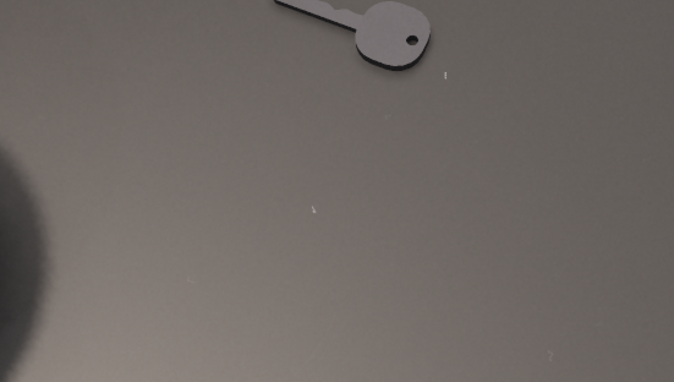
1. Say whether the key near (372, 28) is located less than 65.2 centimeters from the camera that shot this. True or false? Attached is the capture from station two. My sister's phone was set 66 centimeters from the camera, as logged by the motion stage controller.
True
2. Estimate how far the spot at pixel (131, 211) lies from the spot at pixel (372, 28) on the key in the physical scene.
~10 centimeters
